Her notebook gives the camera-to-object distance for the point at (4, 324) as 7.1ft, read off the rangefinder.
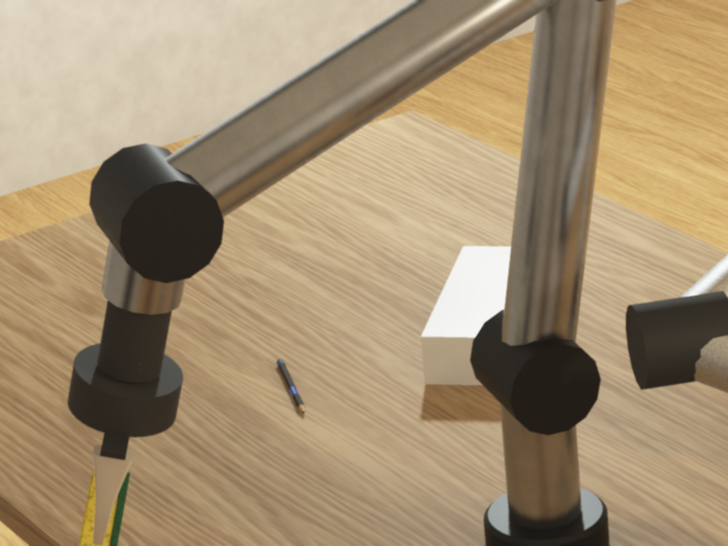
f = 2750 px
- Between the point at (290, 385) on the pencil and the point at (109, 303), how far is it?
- 1.5ft
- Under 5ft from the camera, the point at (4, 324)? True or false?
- false
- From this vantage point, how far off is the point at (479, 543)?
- 5.8ft
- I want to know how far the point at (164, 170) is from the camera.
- 5ft
